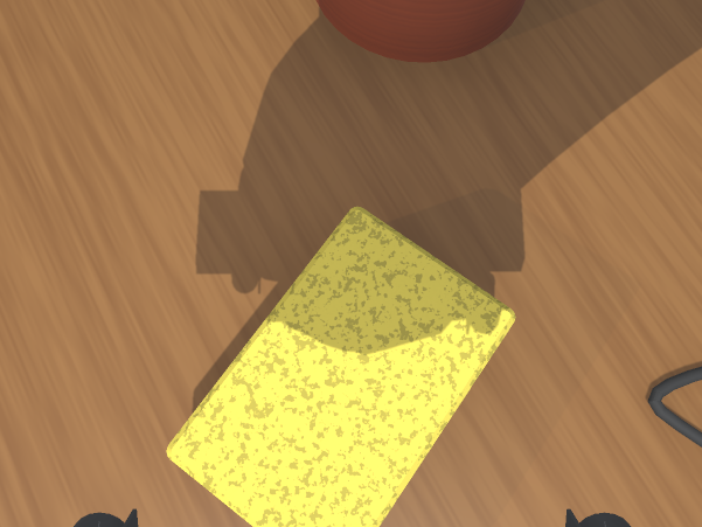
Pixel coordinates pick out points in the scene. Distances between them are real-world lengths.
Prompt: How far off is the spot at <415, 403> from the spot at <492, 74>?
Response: I'd say 14.3 cm.

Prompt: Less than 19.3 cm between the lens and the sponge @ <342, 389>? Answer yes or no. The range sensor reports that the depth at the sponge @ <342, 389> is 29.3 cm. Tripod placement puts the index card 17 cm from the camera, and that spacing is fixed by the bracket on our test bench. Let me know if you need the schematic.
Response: No.

